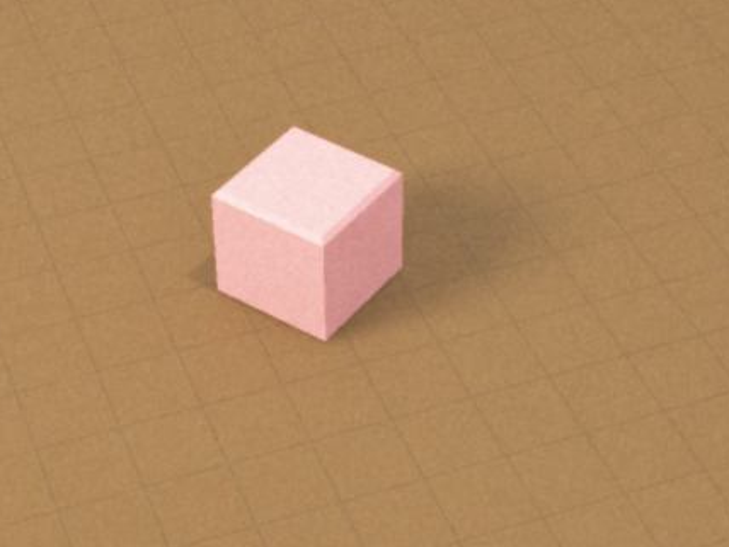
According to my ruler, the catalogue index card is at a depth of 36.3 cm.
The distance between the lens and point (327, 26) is 43.9 cm.
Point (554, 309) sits 37.2 cm from the camera.
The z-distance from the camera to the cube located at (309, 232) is 35.2 cm.
